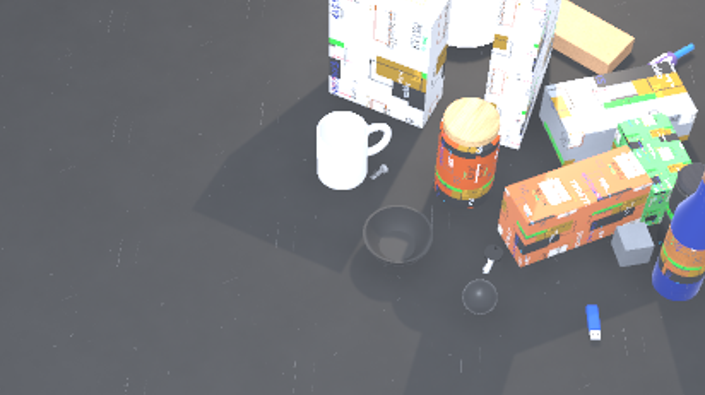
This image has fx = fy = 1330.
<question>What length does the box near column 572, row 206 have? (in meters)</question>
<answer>0.2 metres</answer>
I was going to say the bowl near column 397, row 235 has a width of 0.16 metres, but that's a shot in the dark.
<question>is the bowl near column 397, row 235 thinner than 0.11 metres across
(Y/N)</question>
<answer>Y</answer>
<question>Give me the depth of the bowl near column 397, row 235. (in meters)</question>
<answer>1.71 metres</answer>
